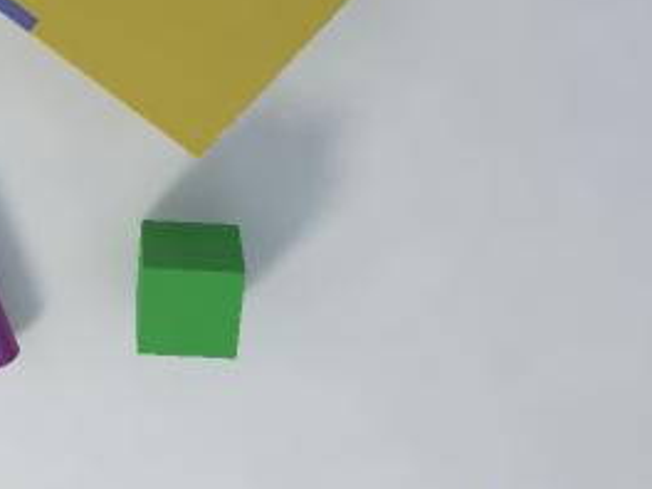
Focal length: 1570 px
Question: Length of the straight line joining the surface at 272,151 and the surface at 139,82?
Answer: approximately 6.8 cm

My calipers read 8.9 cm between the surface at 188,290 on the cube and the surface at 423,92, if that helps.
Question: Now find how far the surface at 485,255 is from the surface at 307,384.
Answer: approximately 7 cm

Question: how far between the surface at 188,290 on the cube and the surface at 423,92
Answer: 8.9 cm

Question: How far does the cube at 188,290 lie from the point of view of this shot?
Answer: approximately 45.6 cm

